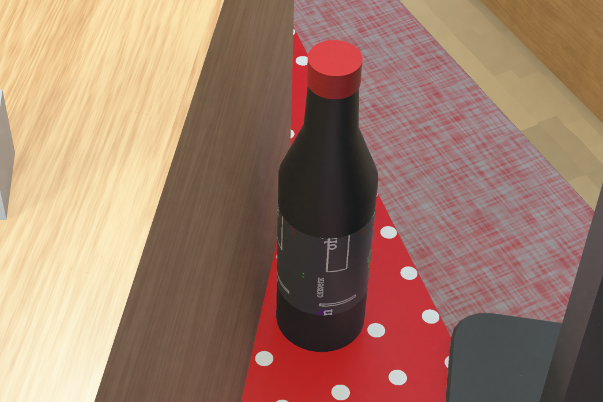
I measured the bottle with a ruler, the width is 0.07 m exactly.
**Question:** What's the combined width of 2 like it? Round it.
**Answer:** 0.14 m

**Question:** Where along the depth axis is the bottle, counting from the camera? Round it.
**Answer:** about 0.85 m

